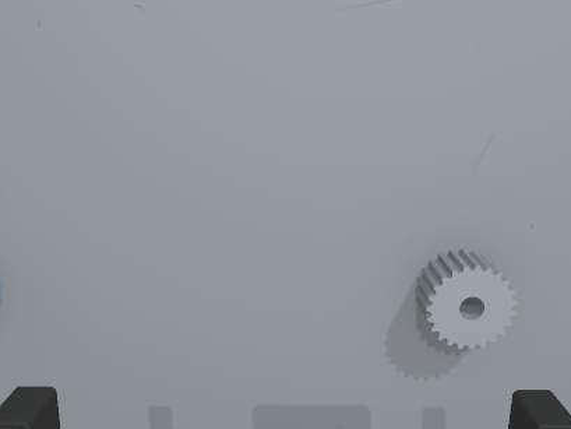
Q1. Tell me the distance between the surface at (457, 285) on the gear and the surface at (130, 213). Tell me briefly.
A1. It comes to 136 millimetres.

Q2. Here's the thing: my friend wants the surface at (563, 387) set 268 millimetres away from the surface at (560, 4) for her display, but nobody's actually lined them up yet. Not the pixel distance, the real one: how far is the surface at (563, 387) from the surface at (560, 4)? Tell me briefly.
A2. Straight line: 168 millimetres.

